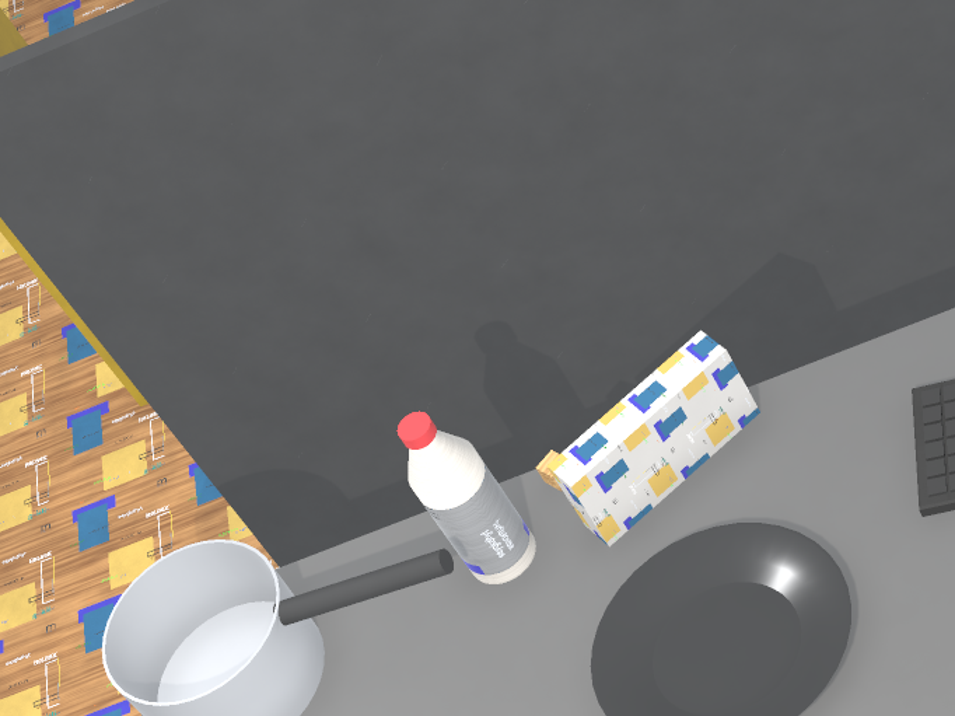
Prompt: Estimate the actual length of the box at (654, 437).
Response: 0.18 m

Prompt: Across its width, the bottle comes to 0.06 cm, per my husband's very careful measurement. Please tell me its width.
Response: I think there's been a mix-up: it looks like 0.06 m, not 0.06 cm.

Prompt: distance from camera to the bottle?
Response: 2.54 m

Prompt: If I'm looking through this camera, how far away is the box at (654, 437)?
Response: 2.57 m

